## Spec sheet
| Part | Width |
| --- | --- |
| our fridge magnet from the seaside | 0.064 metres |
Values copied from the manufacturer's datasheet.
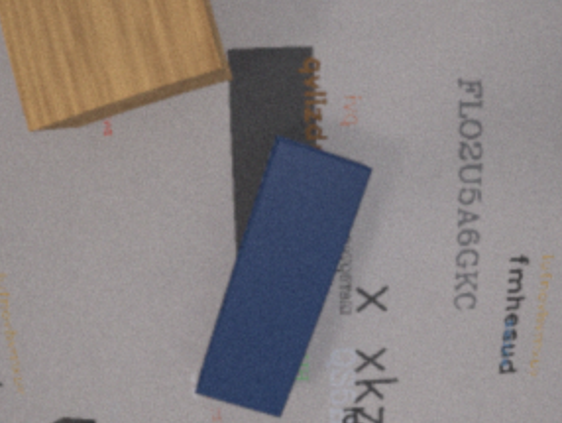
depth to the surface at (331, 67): 0.192 metres.
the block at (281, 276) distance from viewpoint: 0.182 metres.
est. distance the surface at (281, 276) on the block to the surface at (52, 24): 0.105 metres.
